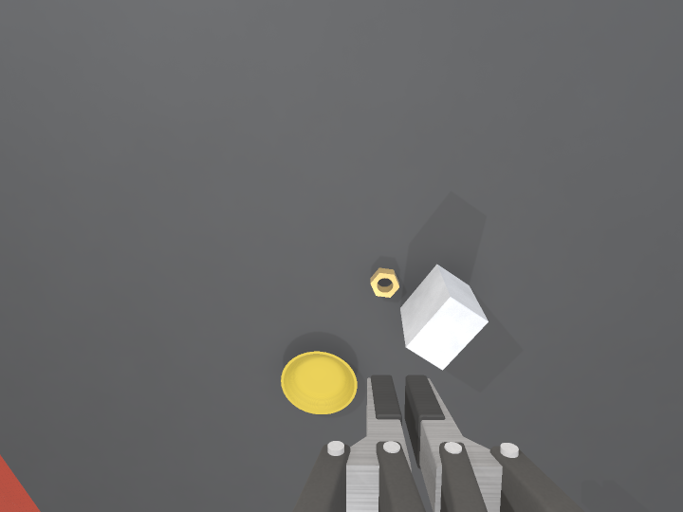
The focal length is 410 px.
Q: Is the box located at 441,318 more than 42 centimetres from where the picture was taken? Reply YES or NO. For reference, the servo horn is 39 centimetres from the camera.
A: NO.
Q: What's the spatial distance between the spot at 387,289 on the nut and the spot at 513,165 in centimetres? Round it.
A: Roughly 17 centimetres.
